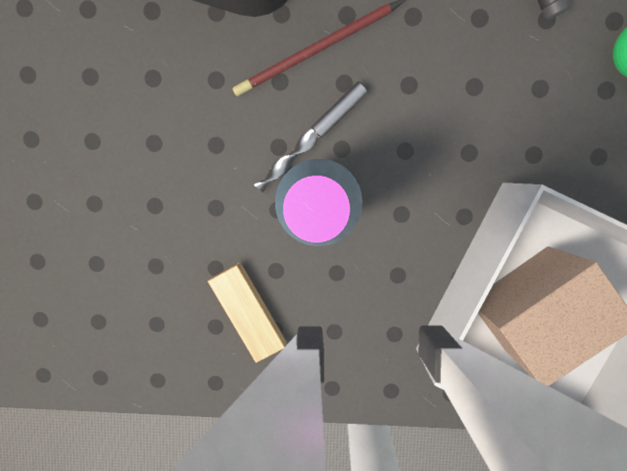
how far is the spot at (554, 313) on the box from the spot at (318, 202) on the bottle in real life ~18.7 cm
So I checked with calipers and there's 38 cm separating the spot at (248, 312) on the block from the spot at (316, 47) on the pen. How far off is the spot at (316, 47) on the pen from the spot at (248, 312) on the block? Straight line: 38 cm.
